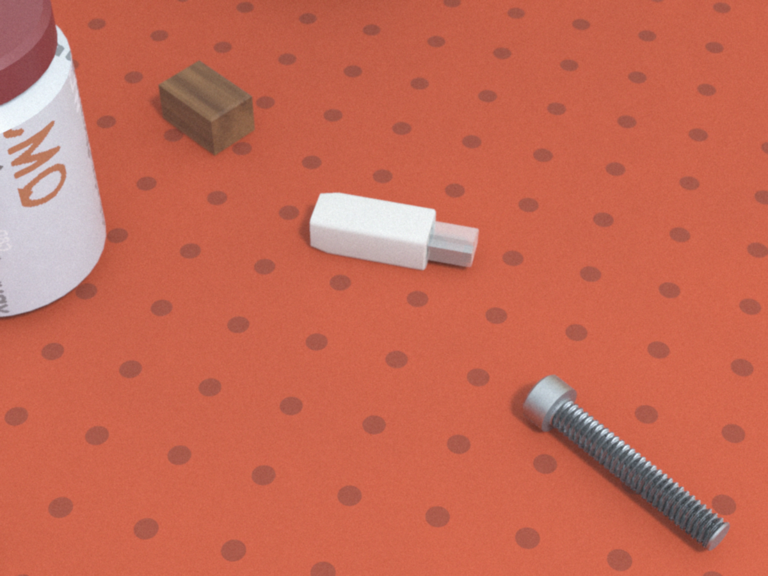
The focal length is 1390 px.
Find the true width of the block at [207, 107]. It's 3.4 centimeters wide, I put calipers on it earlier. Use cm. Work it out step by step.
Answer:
Real size = 3.4 cm, as given
No estimate is needed, so the answer is 3.4 cm.
